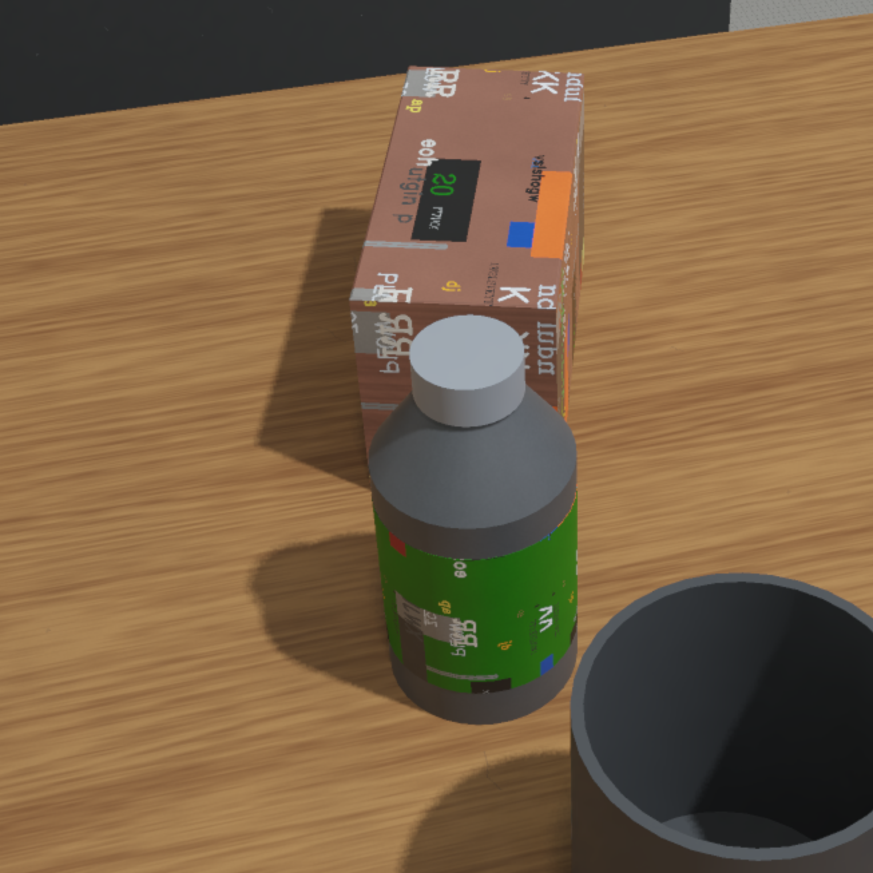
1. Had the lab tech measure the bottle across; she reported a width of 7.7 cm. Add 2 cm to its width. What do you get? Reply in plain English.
It works out to 9.7 cm.
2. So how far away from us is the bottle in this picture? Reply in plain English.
The camera is separated from the bottle by 66.1 cm.
